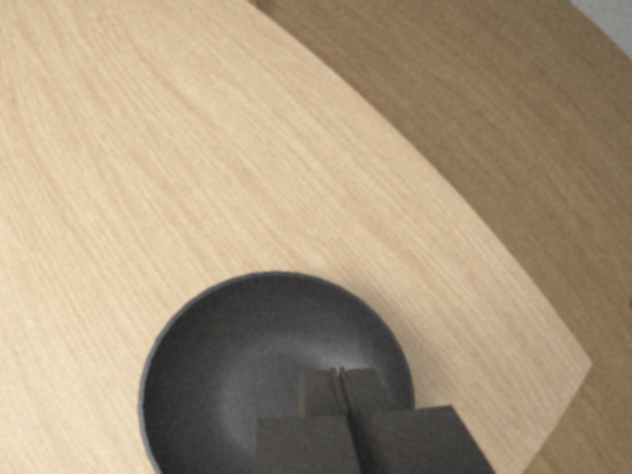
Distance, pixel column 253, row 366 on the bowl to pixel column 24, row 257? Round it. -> about 19 cm
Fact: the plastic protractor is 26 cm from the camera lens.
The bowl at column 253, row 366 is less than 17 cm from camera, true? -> no
